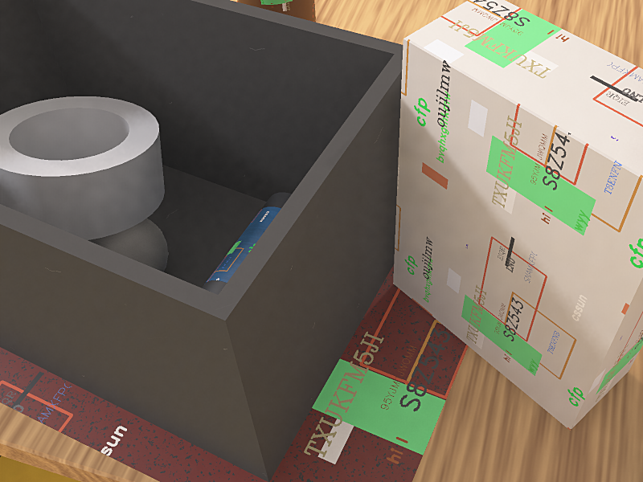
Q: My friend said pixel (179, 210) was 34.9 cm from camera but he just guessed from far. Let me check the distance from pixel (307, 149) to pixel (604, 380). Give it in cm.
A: about 23.6 cm
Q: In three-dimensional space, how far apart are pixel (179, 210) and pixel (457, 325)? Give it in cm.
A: about 23.1 cm
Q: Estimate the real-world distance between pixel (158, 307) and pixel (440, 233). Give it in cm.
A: about 18.2 cm
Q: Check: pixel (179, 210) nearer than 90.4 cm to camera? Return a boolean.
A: true
